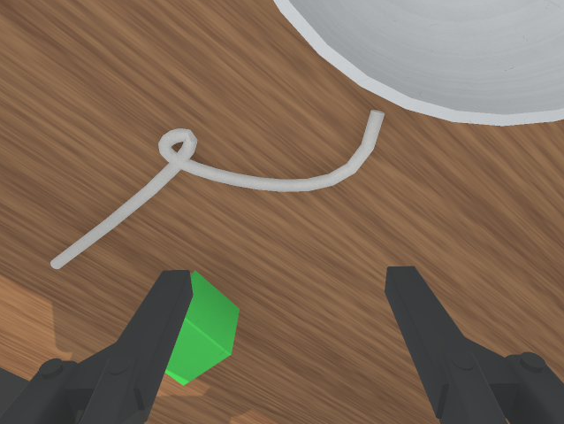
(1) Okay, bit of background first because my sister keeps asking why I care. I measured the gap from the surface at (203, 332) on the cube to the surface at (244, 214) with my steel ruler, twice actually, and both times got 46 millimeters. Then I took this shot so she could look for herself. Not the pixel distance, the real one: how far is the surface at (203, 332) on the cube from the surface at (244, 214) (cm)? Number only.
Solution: 4.6
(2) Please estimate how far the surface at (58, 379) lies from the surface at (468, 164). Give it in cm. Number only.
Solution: 13.4
